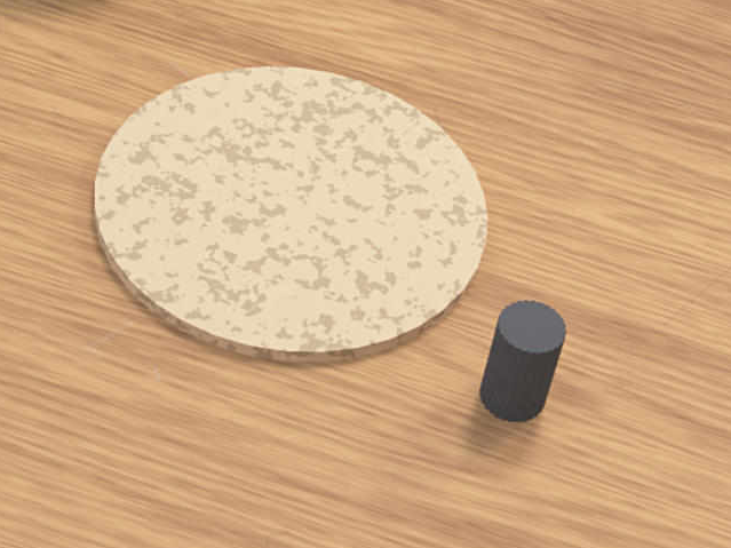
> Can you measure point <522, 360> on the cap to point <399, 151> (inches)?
approximately 3.7 inches
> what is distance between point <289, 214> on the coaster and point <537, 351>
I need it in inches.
approximately 3.4 inches
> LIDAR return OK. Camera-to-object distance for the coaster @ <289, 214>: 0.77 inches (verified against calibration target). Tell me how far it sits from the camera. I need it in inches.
That 0.77 inches doesn't fit this picture. I'd estimate 20.9 inches.
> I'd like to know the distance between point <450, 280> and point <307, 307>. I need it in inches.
approximately 1.5 inches
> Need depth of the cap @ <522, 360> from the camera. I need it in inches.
approximately 18.9 inches
